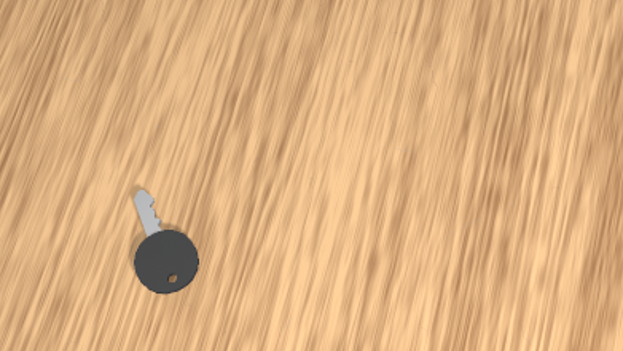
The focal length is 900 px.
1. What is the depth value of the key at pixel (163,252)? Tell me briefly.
Close to 38.1 cm.
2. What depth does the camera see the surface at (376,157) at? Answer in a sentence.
The camera is 39.3 cm from the surface at (376,157).
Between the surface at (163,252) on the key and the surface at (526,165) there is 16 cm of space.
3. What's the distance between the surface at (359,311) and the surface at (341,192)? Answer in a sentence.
It comes to 5.3 cm.
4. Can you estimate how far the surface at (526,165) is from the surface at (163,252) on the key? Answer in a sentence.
No need to estimate: it's 16 cm.
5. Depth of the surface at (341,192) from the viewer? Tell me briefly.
39.2 cm.
